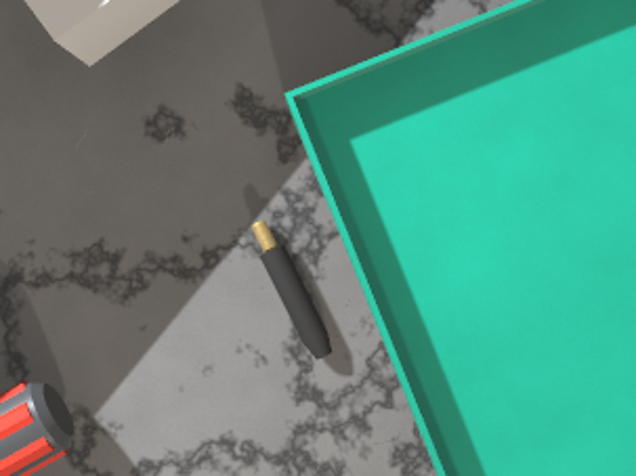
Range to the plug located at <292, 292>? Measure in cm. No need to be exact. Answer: 35cm
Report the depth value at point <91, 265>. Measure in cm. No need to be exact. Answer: 35cm
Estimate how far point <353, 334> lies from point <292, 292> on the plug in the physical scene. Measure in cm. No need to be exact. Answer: 3cm
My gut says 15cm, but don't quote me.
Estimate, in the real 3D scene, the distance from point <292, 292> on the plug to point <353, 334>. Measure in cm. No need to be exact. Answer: 3cm
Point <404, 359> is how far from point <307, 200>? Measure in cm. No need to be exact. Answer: 7cm
